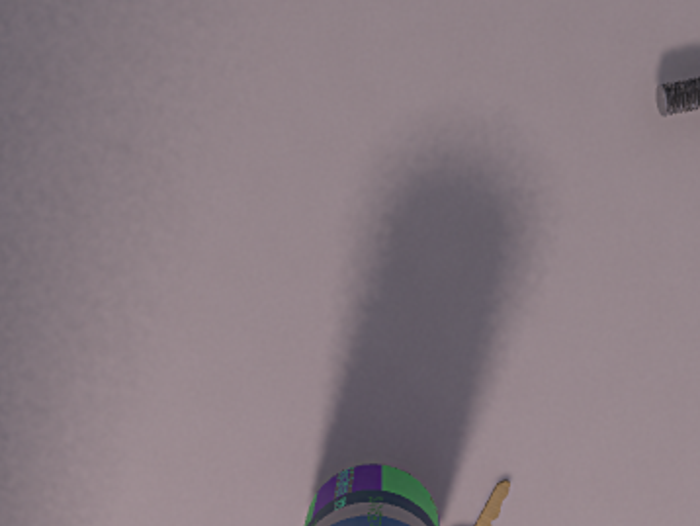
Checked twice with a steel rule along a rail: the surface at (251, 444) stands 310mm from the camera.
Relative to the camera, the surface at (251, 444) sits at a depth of 310mm.
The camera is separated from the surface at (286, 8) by 294mm.
